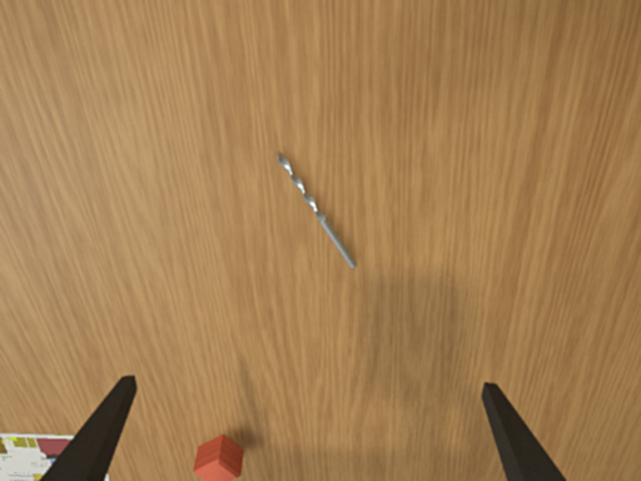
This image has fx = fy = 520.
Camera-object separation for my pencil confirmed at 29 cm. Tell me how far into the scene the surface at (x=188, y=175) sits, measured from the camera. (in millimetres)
186 millimeters

